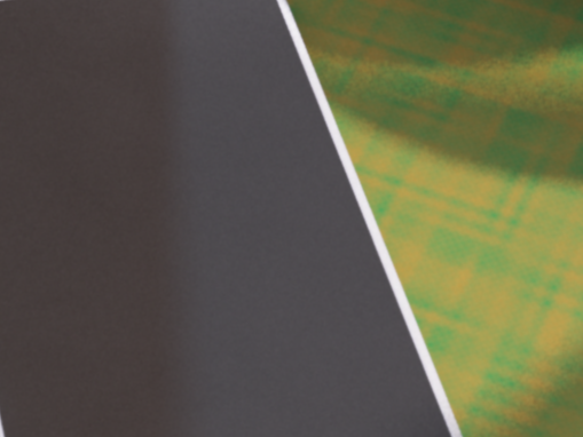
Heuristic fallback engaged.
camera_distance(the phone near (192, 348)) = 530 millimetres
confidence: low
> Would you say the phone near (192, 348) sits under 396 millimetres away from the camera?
yes
